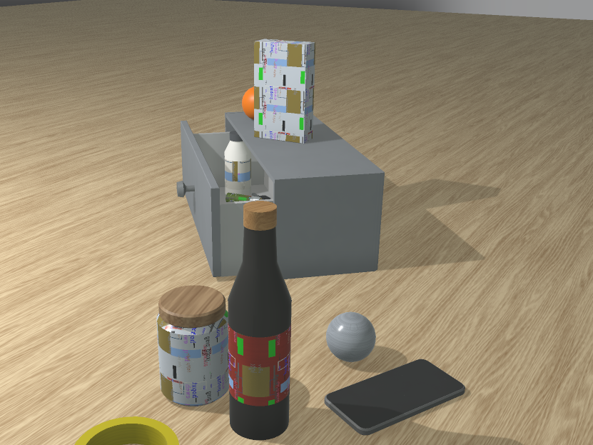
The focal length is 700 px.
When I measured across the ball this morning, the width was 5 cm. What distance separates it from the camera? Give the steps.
True size ≈ 5.0 cm (your figure)
Edge pixels: (333, 354), (368, 319)
Size in pixels = √((368 - 333)² + (354 - 319)²) = 49 px
Distance = focal length · true size / size in pixels = 700 · 5.0 / 49 = 71.4 cm
